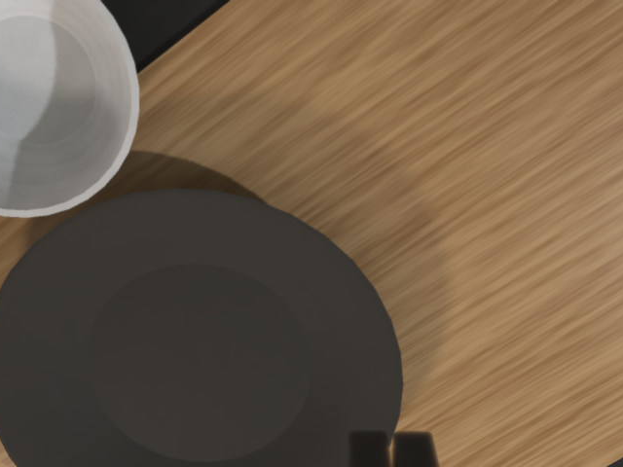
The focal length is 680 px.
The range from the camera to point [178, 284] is 12.3 inches.
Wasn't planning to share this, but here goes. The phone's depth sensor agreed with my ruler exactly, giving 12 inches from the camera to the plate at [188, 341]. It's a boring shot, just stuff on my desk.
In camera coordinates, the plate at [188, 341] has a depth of 12 inches.
